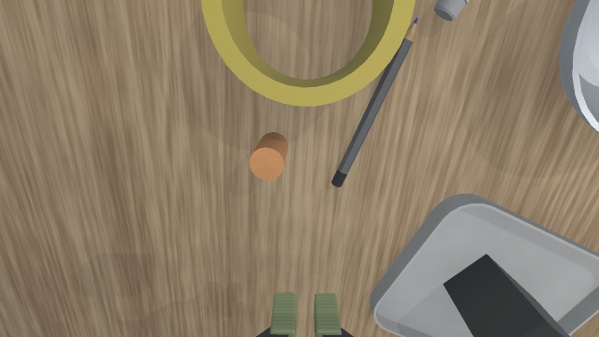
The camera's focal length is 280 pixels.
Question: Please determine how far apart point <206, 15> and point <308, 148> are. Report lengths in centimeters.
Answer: The segment joining point <206, 15> and point <308, 148> has a length of 10.3 centimetres.

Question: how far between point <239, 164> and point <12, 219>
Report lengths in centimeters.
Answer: Measured point to point, point <239, 164> and point <12, 219> are 19.6 centimetres apart.

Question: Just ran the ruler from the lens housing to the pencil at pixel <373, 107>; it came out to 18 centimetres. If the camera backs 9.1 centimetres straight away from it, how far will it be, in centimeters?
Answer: It works out to 27.1 centimetres.

